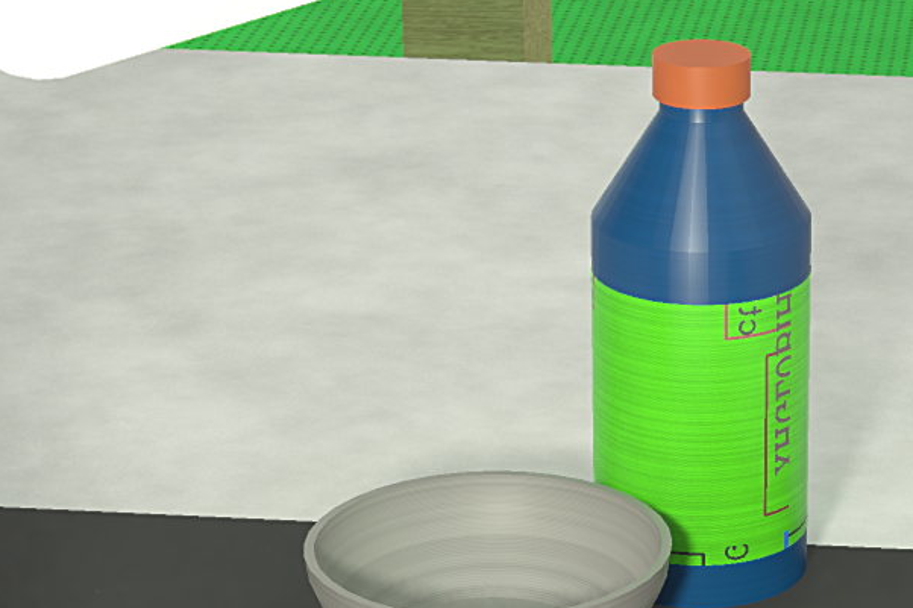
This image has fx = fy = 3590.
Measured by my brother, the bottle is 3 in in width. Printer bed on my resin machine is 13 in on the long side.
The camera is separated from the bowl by 51 in.
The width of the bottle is 3 in.
